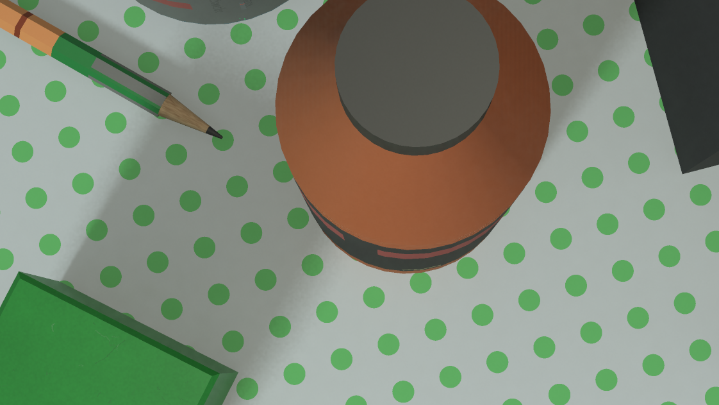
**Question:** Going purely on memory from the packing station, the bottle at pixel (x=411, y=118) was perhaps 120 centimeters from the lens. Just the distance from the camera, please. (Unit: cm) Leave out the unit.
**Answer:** 31.3

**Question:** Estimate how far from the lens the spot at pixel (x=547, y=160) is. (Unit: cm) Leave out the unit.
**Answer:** 48.2

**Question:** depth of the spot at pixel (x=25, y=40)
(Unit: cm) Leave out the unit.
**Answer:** 48.3

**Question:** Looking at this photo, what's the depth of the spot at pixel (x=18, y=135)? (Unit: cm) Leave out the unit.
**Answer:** 48.6

